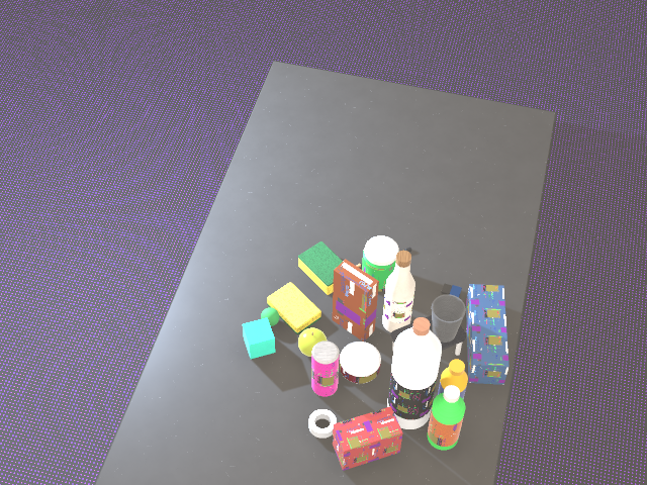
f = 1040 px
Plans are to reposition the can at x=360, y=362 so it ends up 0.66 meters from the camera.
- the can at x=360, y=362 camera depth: 2.13 meters.
